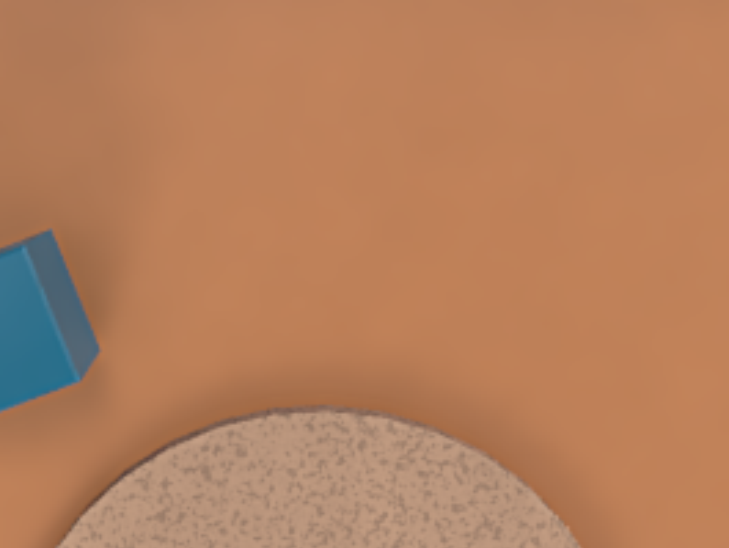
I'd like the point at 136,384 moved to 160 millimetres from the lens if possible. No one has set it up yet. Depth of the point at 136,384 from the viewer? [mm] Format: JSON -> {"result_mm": 177}
